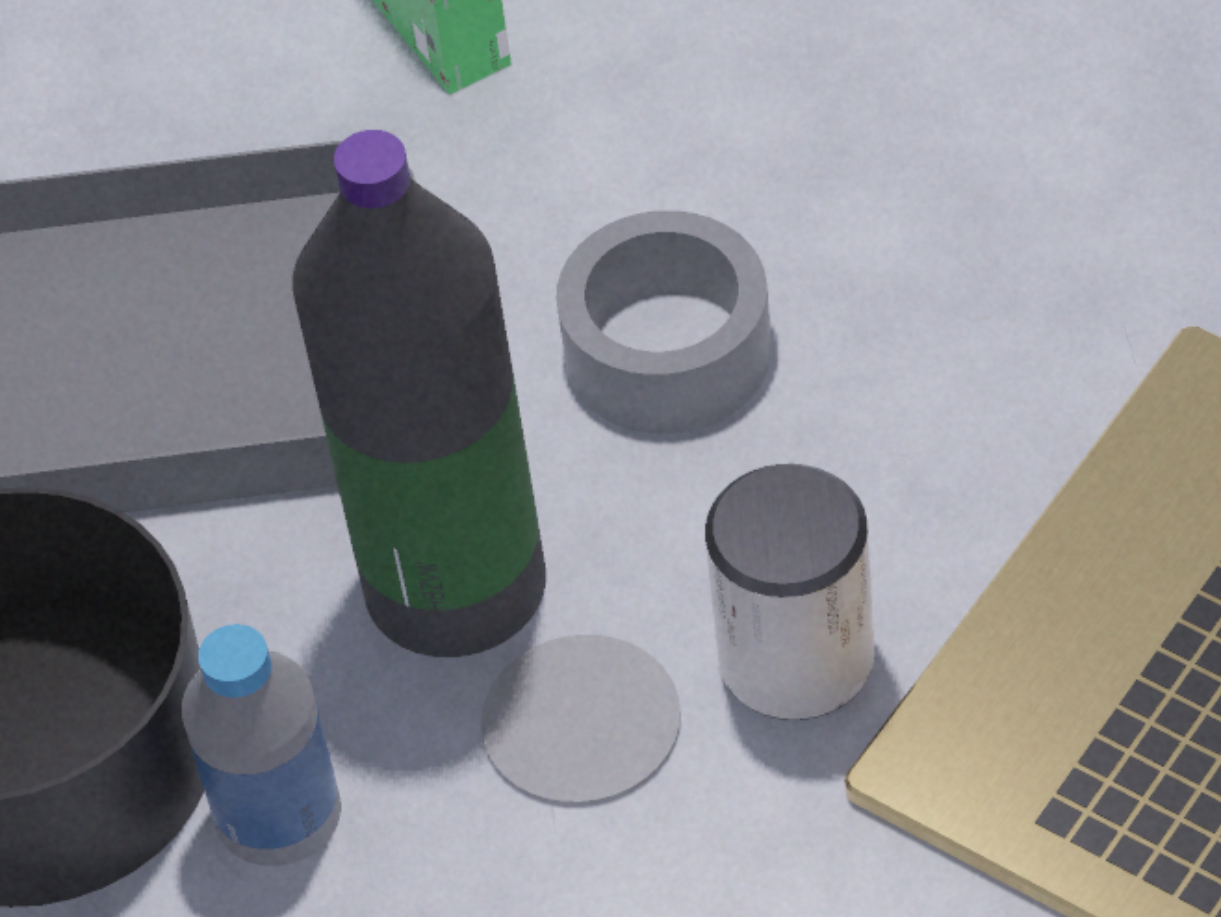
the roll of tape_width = 10 centimetres
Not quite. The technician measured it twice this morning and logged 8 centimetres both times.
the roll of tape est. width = 8 centimetres
